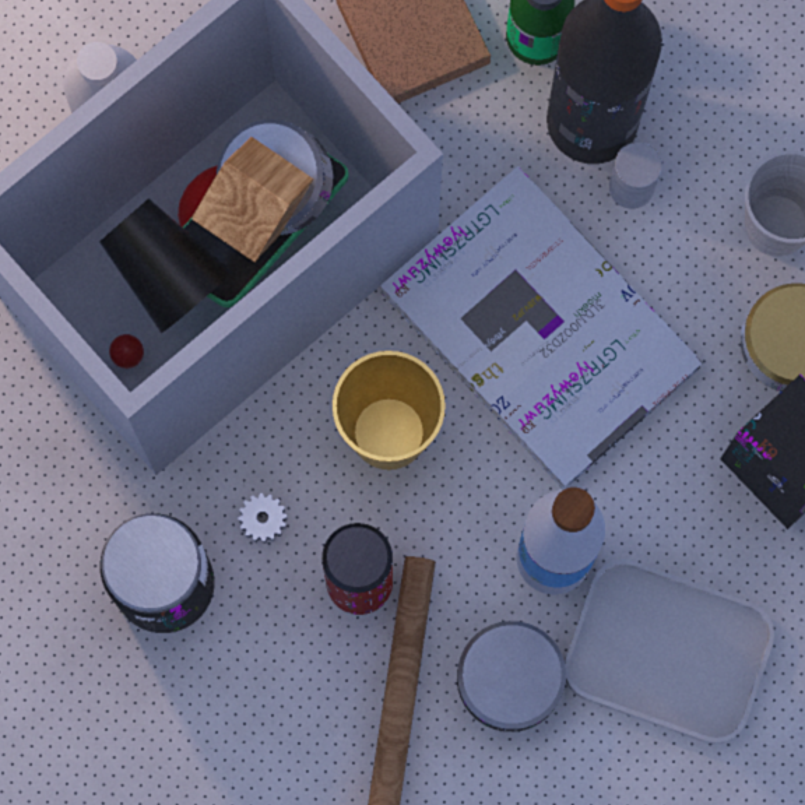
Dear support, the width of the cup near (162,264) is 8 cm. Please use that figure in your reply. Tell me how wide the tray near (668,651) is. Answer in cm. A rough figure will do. 15 cm wide.
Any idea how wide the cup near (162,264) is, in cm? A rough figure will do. 8 cm
